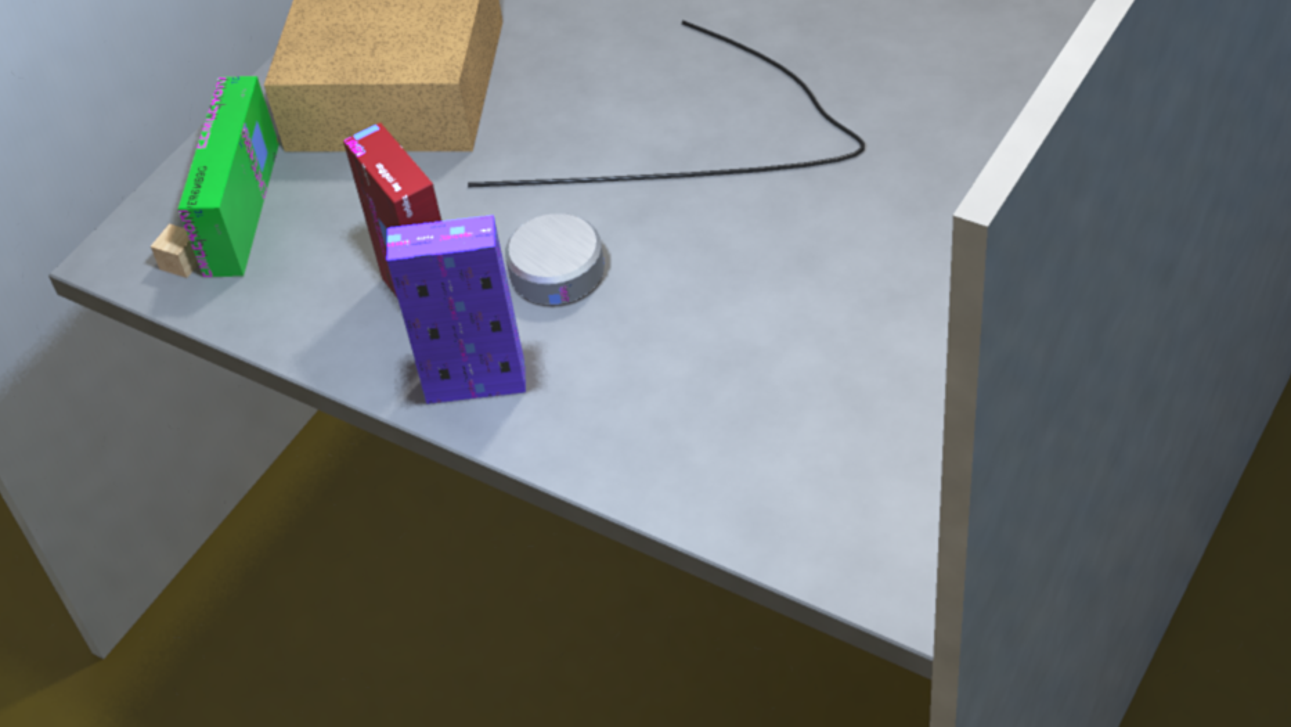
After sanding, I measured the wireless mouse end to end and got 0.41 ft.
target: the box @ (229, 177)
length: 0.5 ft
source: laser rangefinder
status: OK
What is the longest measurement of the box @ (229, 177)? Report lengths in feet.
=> 0.5
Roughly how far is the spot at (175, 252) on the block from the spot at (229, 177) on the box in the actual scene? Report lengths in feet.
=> 0.2
